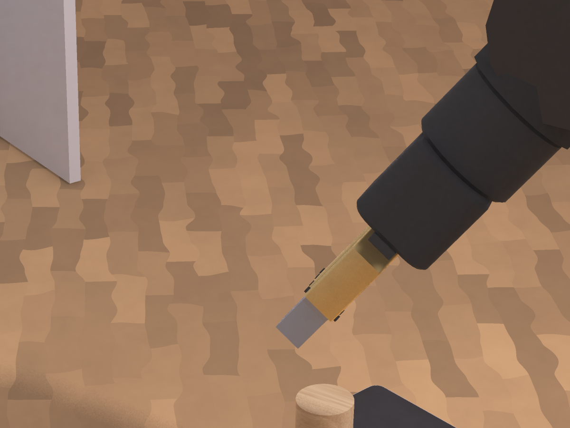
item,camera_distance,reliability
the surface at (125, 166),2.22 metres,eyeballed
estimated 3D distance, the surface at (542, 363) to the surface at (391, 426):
0.19 metres
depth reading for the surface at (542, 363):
1.56 metres
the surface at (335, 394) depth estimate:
1.36 metres
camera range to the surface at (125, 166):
1.93 metres
